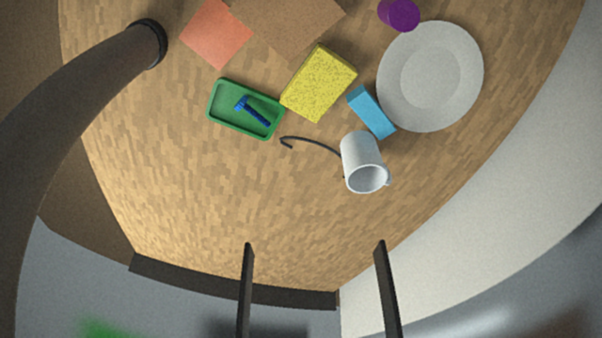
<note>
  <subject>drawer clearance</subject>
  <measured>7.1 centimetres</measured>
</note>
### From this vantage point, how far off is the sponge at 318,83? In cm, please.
About 32.6 centimetres from the camera.

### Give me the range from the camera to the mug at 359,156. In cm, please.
About 37.5 centimetres from the camera.

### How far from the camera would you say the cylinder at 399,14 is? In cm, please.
Roughly 23.4 centimetres.

